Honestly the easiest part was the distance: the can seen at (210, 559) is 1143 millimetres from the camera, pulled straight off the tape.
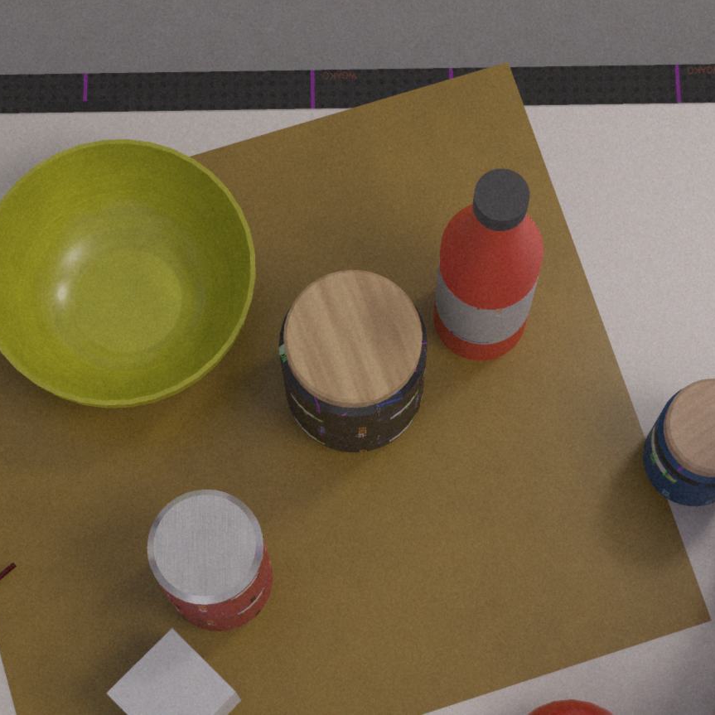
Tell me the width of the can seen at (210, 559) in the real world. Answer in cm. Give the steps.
Depth = 114.3 cm (your figure)
Edge pixels: (161, 585), (261, 535)
Size in the image = sqrt((261 - 161)^2 + (585 - 535)^2) = 112 px
Focal length: about 2020 px
Actual size = depth * size in the image / focal length = 114.3 * 112 / 2020 = 6.3 cm
